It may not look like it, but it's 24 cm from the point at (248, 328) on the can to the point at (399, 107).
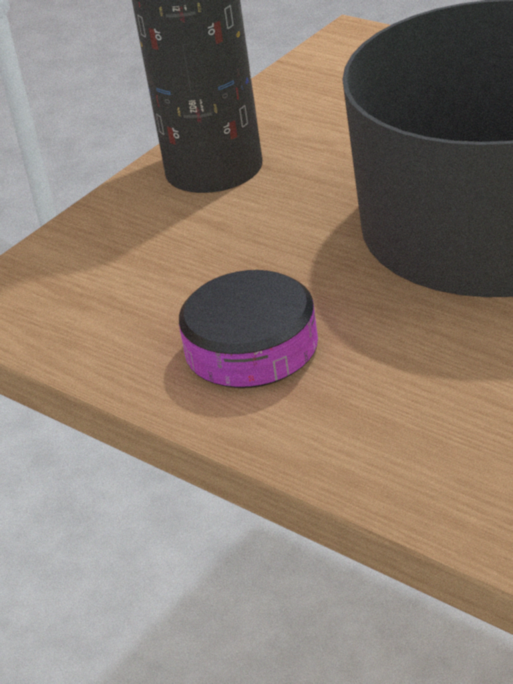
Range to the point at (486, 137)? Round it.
The camera is 102 cm from the point at (486, 137).

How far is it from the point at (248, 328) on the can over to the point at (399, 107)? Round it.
24 cm

